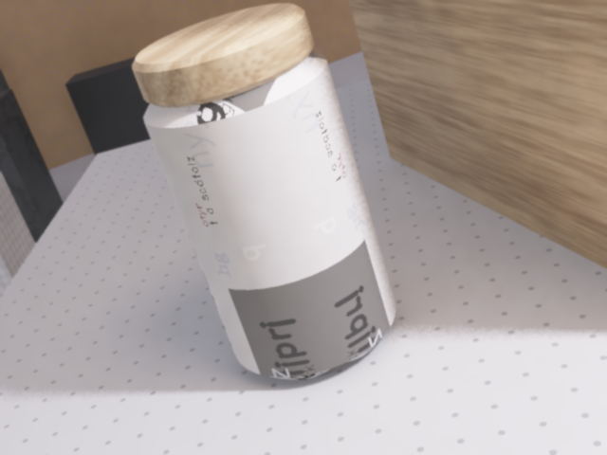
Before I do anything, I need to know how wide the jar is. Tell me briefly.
roughly 6 centimeters
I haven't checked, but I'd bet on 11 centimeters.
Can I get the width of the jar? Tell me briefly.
6 centimeters, roughly.
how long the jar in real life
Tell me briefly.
Approximately 13 centimeters.
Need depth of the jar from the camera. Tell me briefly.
Somewhere near 28 centimeters.
